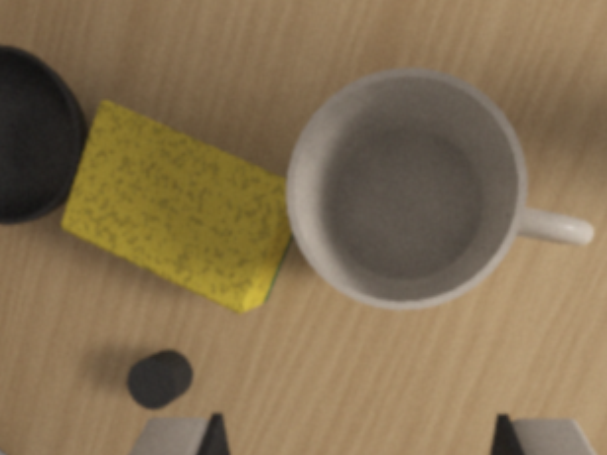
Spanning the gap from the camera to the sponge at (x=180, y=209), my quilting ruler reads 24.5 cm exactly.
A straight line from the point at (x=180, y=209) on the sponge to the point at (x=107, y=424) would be 16.4 cm long.
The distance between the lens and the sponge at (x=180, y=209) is 24.5 cm.
